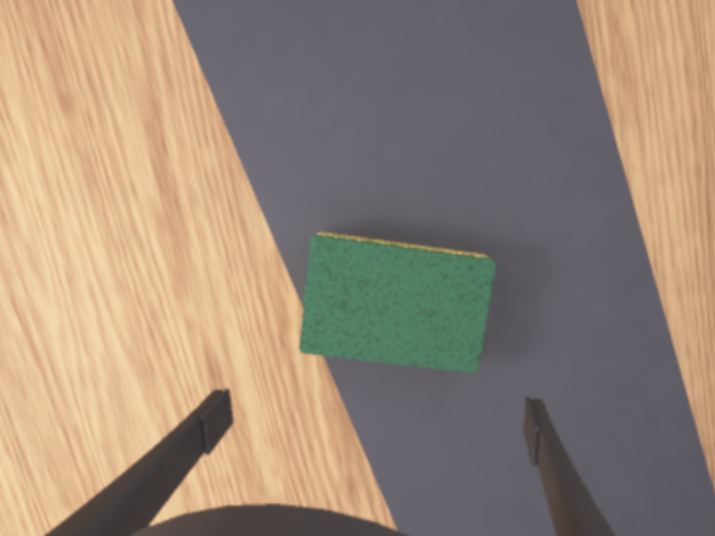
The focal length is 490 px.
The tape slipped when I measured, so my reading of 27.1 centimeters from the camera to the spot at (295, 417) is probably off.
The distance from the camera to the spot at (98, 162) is 29.3 centimeters.
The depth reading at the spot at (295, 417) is 30.7 centimeters.
